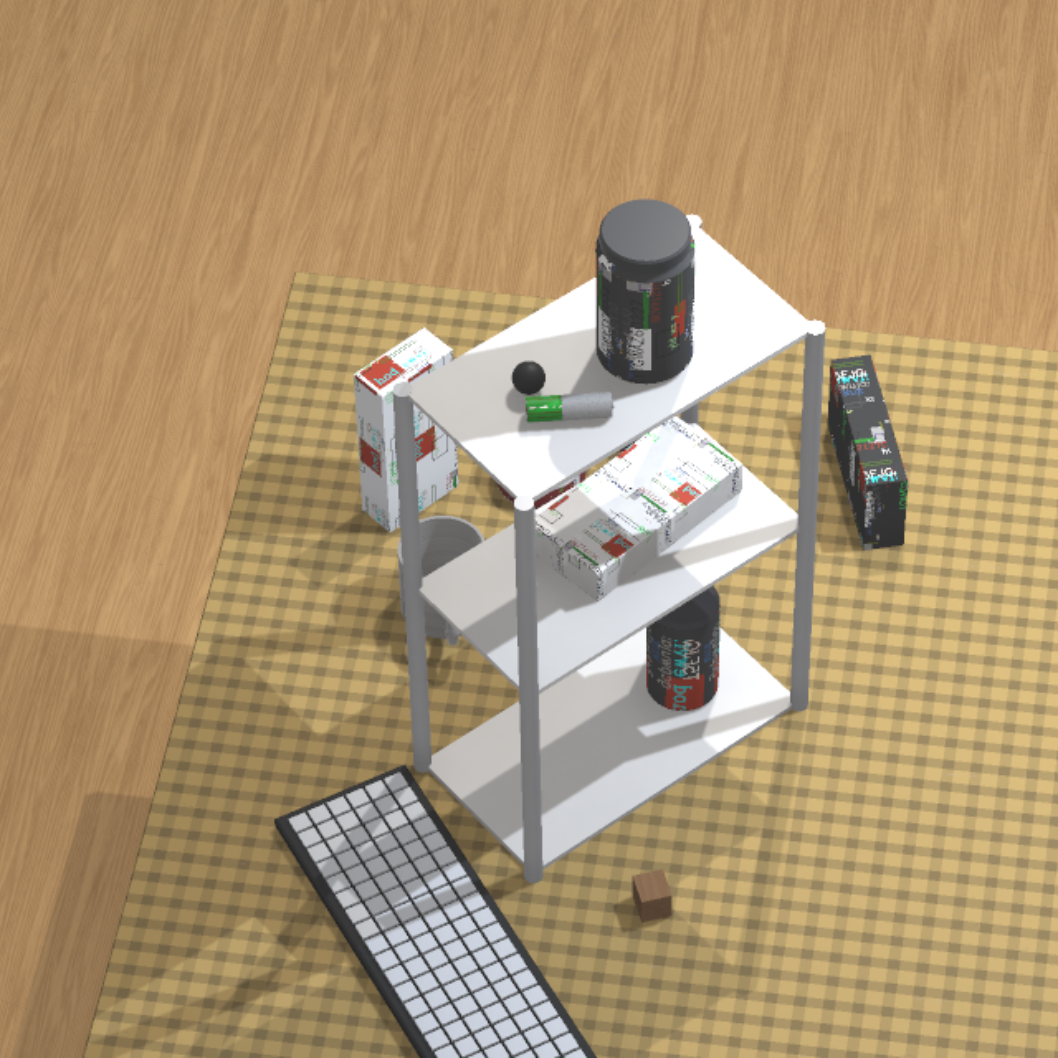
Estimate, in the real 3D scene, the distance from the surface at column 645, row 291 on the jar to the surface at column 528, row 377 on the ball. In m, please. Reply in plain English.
They're about 0.13 m apart.
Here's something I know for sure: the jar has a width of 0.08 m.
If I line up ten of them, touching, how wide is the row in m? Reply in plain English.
It works out to 0.8 m.
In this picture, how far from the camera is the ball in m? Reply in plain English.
The depth is 3.83 m.
